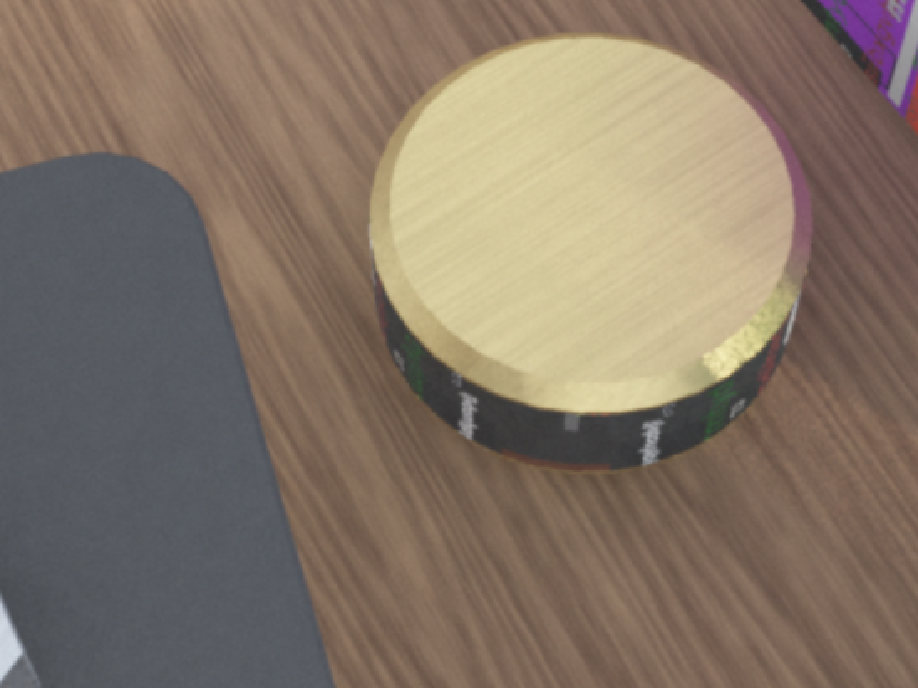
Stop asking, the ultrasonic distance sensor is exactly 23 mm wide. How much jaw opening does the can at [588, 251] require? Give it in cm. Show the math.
Depth ≈ 42.8 cm
Edges: (371, 253), (809, 253)
Span in pixels = 809 − 371 = 438 px
Focal length ≈ 2250 px
True span = depth × span in pixels / focal length = 42.8 × 438 / 2250 = 8.3 cm
